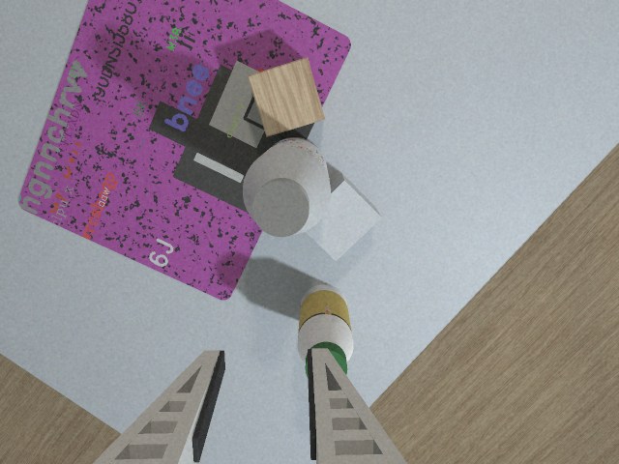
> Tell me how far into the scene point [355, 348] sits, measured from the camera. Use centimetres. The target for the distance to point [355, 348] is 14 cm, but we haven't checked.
47.8 cm
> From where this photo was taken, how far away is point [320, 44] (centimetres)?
41.2 cm
